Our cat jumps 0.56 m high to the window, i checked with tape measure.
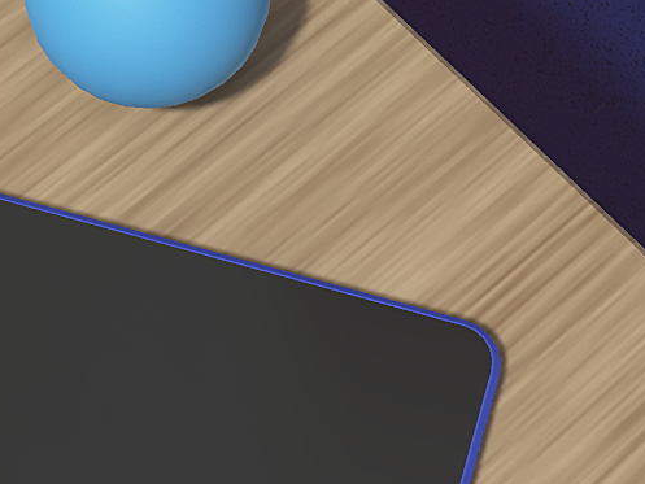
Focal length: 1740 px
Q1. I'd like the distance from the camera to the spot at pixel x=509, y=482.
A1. 0.382 m

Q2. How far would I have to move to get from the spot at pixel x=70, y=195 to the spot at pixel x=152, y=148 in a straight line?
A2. 0.022 m

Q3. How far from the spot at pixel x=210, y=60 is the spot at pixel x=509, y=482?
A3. 0.114 m

